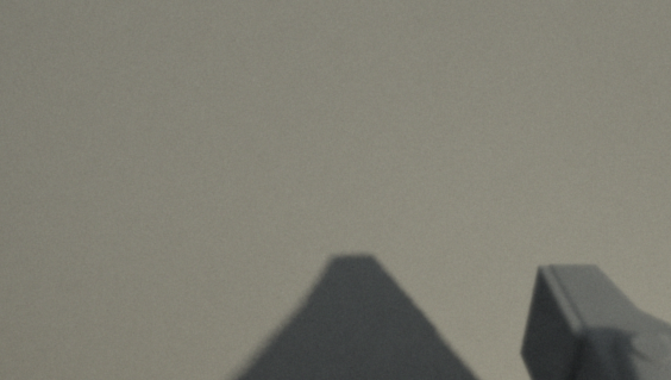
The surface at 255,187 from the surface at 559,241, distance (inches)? 2.9 in.
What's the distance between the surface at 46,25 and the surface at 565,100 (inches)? 5.7 in.
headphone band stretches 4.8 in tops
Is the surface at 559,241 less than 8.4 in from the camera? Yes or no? Yes.
